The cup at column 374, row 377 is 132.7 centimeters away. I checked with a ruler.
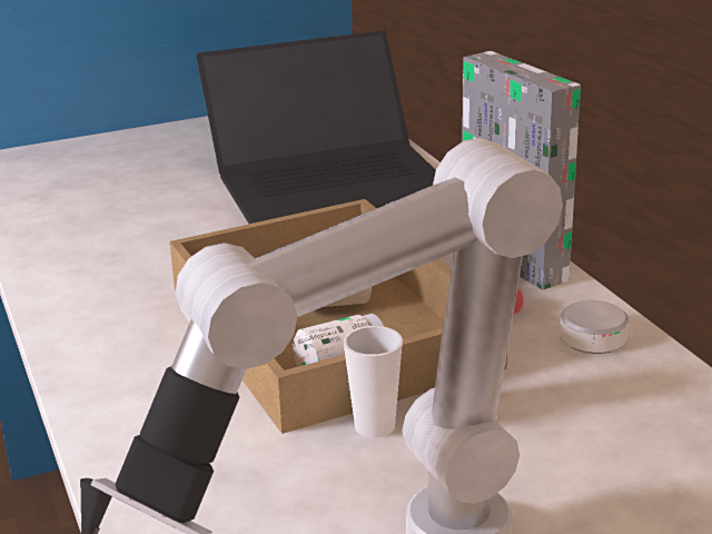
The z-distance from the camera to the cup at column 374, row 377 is 132.7 centimeters.
